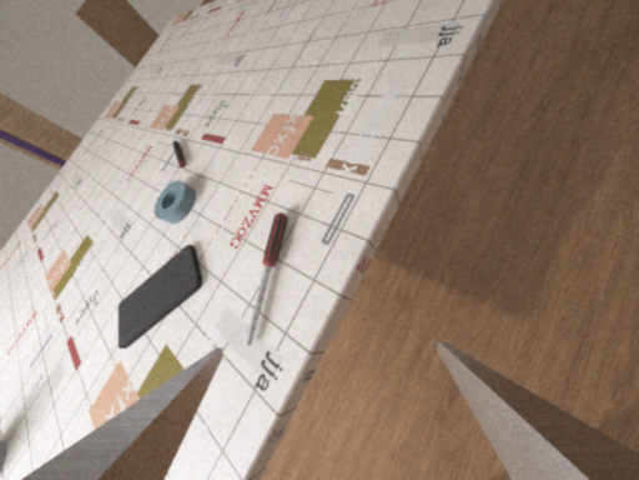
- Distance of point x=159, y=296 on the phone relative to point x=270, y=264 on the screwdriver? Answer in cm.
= 16.9
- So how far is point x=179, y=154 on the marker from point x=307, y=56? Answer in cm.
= 26.1
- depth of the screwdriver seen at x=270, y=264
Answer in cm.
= 23
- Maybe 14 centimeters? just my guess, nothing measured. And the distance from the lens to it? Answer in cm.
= 23
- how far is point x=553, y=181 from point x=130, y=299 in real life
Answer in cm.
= 124.8
